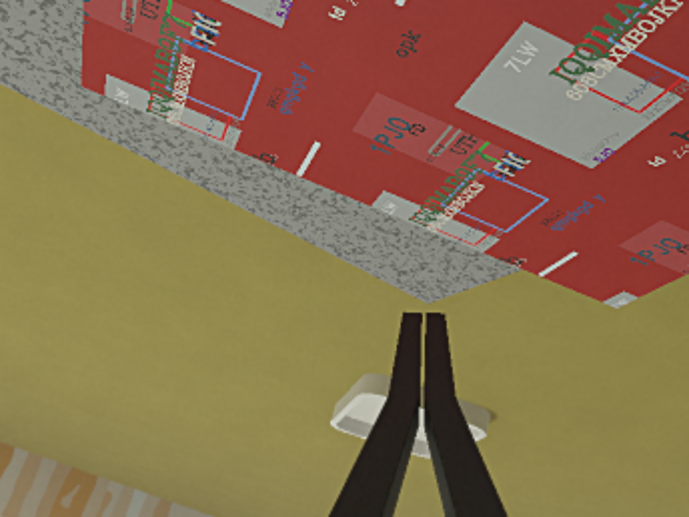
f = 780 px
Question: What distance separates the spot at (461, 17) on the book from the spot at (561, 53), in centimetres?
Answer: 2.9 cm

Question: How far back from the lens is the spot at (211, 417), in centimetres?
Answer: 82.2 cm

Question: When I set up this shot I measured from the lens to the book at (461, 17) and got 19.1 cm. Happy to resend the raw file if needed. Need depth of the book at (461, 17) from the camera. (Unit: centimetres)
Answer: 19.1 cm

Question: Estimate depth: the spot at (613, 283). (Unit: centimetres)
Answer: 29 cm

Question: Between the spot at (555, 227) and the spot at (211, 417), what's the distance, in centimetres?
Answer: 56.2 cm

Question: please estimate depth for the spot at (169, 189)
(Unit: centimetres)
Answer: 35.9 cm

